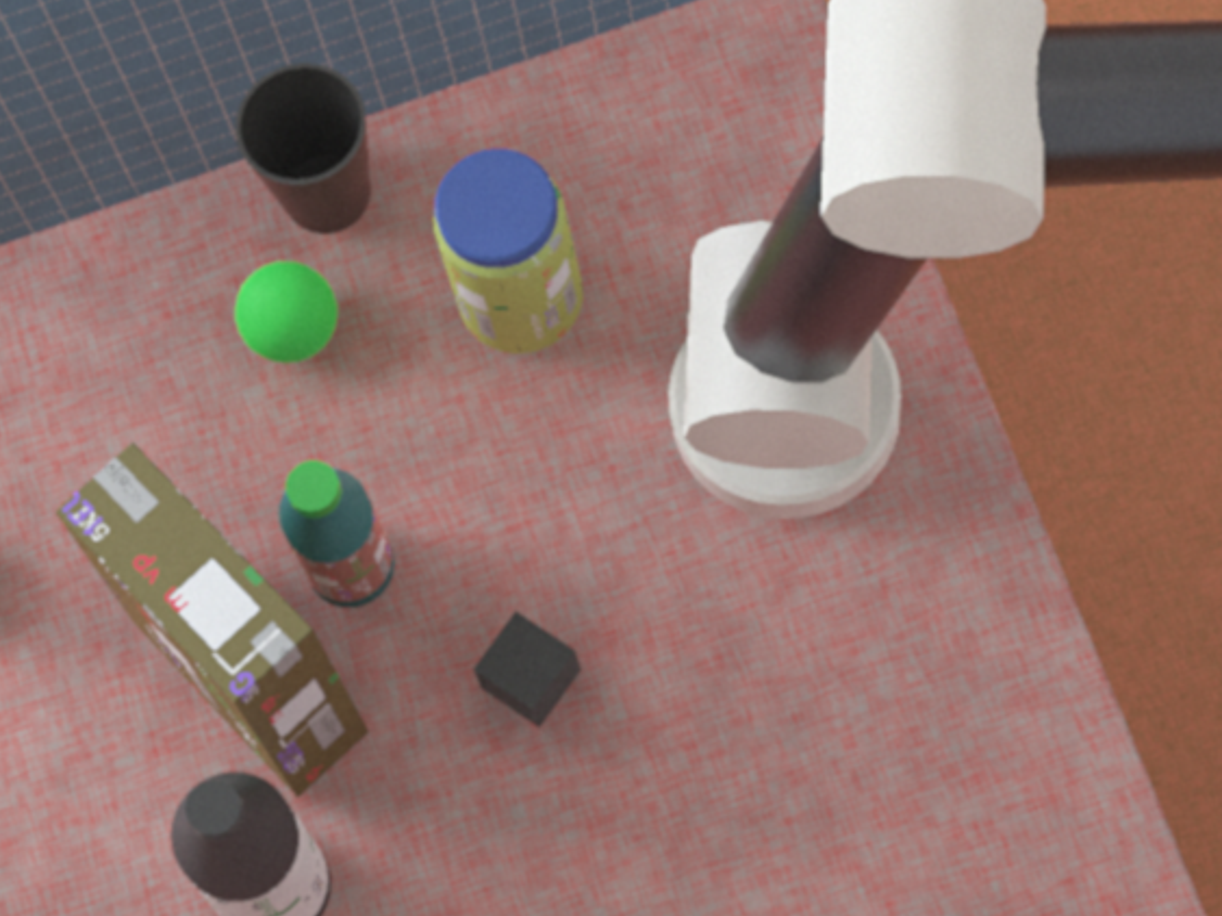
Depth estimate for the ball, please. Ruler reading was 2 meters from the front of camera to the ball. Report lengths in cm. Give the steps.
Distance from the camera = 200.0 cm, as given
So the depth is 200.0 cm.
